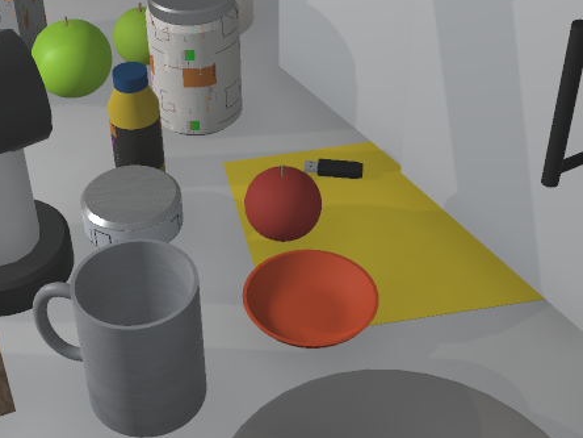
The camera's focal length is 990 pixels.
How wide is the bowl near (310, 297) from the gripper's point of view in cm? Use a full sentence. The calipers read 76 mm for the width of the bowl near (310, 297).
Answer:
In reality, the bowl near (310, 297) is 7.6 cm wide.
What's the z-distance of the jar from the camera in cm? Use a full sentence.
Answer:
The distance between the lens and the jar is 67.8 cm.
